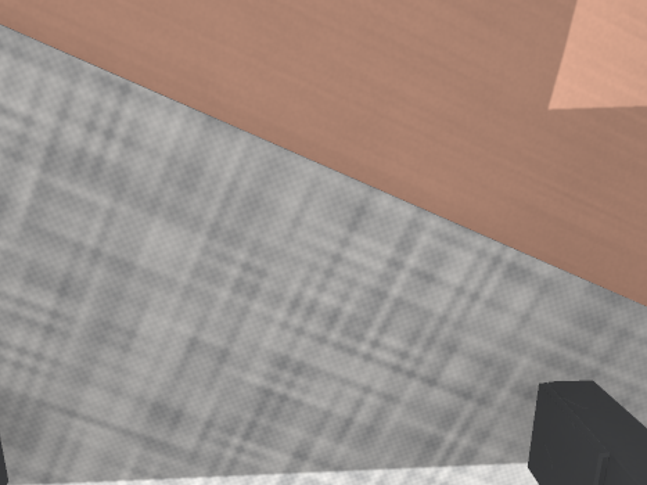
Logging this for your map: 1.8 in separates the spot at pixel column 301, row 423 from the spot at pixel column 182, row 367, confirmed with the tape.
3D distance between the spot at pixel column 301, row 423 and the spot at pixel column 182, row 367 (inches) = 1.8
